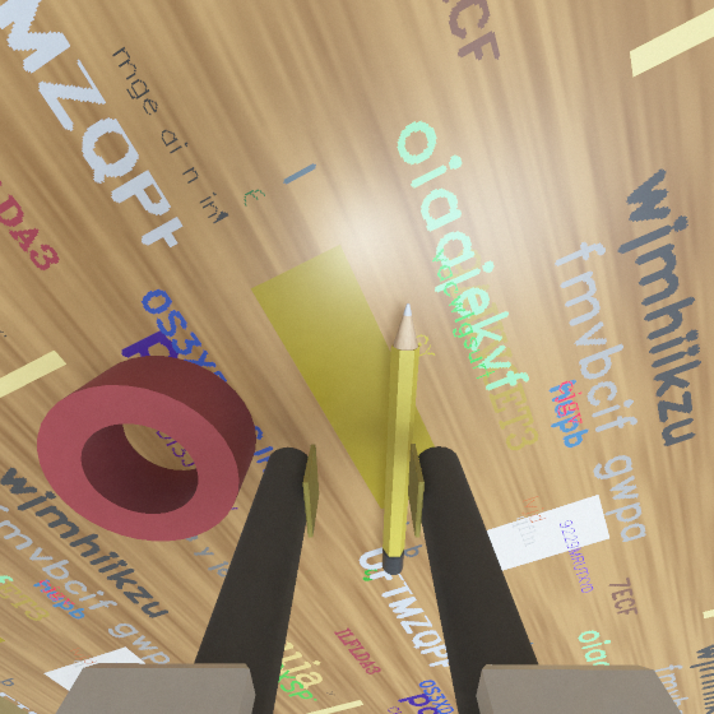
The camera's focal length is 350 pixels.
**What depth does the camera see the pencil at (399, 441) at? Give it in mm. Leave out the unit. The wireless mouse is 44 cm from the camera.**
109

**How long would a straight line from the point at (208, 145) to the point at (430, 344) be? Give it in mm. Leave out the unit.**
77

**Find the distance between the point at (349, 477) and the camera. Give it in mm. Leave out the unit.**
124

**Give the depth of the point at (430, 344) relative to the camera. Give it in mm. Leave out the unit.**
105

